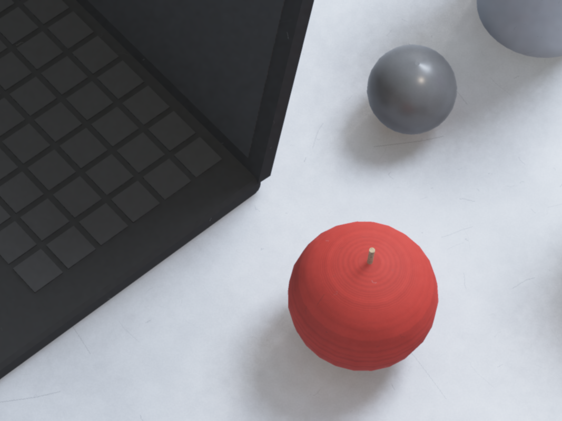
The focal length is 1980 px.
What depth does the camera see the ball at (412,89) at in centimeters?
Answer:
92.1 cm.
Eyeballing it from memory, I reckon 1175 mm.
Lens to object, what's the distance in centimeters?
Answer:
92.1 cm.
